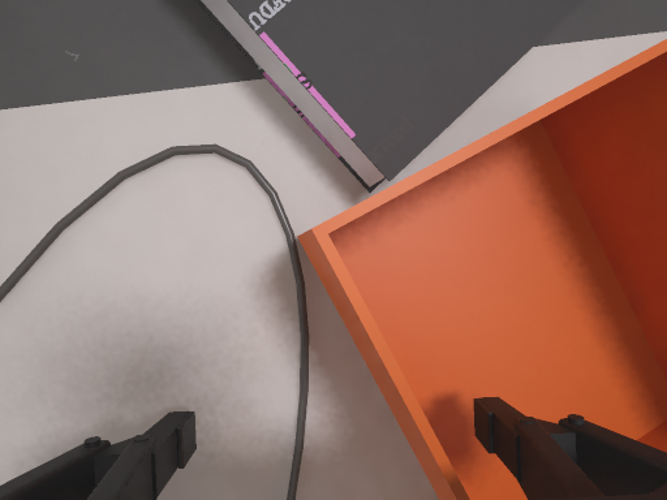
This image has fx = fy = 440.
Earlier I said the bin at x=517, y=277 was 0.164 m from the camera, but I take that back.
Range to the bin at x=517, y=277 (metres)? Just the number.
0.192
